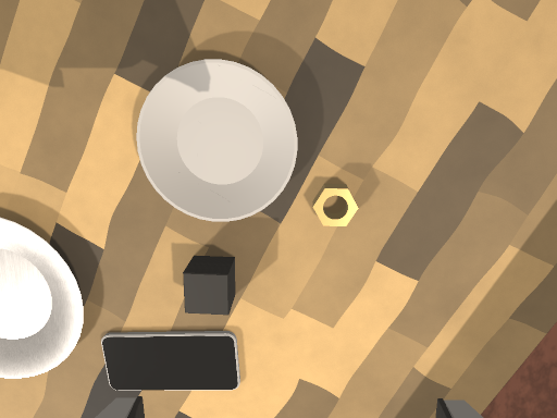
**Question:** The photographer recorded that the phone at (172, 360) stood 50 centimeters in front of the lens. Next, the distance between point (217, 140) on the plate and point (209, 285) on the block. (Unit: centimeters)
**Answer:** 14 centimeters.

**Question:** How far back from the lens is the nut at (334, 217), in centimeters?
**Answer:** 44 centimeters.

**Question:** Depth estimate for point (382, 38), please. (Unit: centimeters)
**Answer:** 40 centimeters.

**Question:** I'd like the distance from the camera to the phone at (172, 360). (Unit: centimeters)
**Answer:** 50 centimeters.

